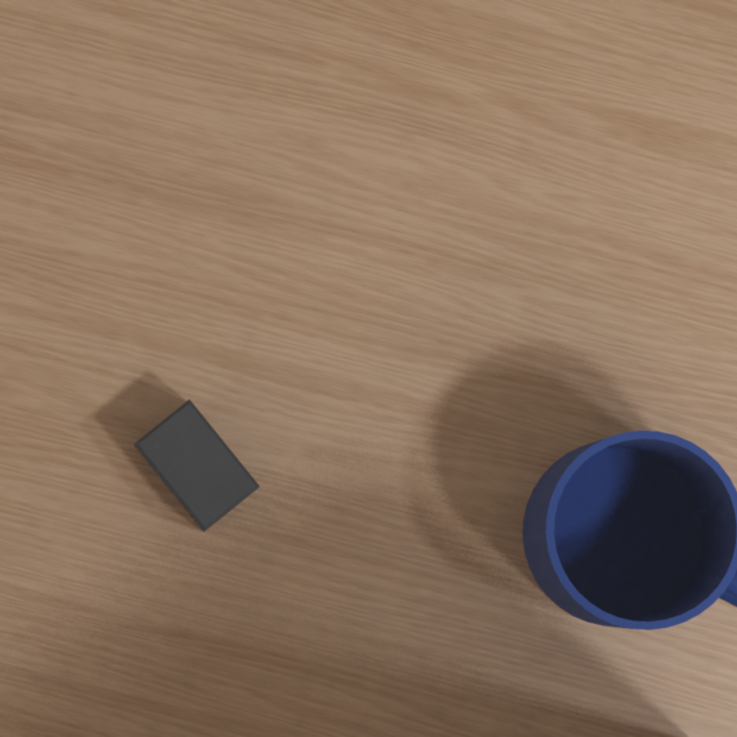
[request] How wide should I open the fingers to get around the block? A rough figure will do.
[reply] 3 cm
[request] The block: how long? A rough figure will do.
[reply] 4 cm
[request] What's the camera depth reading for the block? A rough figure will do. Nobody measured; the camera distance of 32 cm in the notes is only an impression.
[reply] 137 cm
